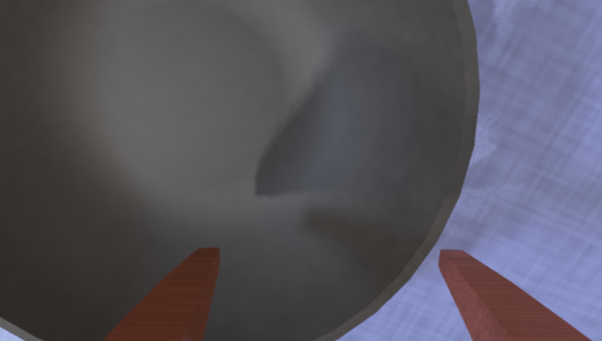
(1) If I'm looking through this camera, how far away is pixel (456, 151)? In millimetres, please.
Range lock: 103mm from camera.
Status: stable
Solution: 103mm
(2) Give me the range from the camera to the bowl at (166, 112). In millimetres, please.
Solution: 134mm
